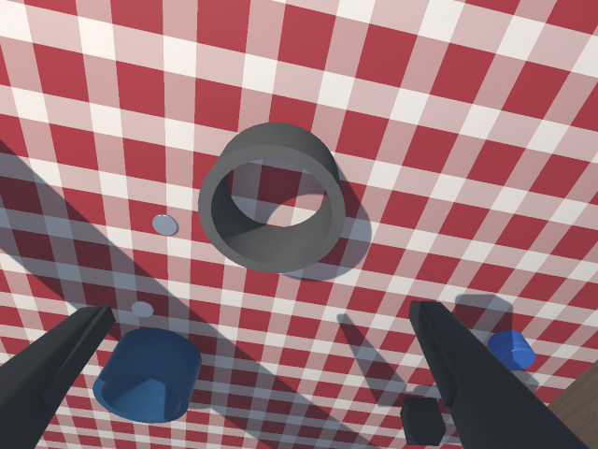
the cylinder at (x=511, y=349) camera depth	307 mm
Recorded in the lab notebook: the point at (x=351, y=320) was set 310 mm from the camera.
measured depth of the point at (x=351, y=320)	310 mm
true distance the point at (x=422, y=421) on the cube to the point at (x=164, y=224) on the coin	332 mm
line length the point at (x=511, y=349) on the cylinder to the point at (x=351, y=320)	144 mm
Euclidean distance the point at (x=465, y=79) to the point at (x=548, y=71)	48 mm
